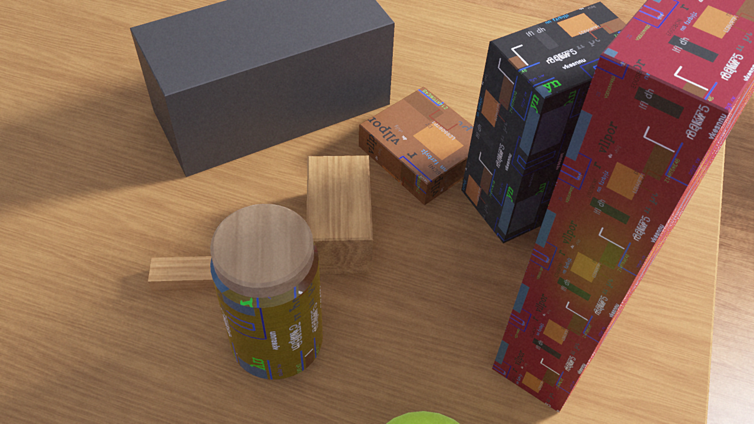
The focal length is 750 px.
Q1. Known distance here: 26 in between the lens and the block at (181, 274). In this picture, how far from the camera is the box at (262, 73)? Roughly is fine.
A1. 27 in from the camera.

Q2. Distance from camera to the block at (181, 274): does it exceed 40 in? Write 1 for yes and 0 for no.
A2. 0

